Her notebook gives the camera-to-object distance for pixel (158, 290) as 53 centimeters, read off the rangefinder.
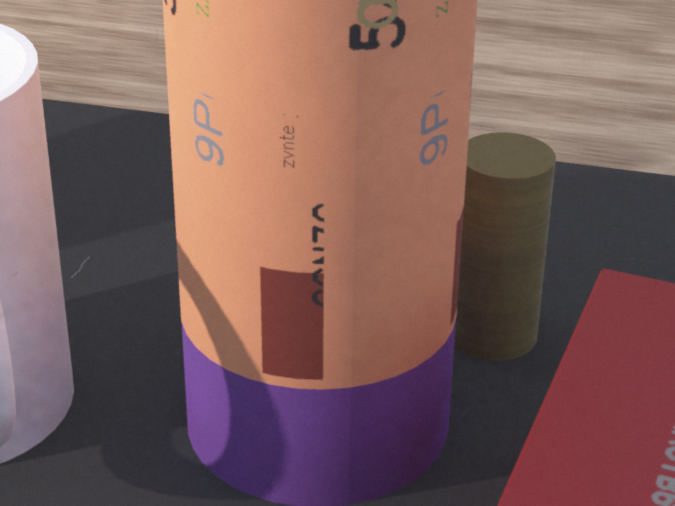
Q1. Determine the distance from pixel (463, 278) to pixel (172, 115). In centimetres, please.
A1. 13.5 centimeters

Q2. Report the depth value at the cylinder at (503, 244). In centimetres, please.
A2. 47.1 centimeters

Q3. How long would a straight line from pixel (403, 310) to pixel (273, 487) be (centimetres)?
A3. 7.2 centimeters

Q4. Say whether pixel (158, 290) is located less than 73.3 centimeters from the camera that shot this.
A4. yep

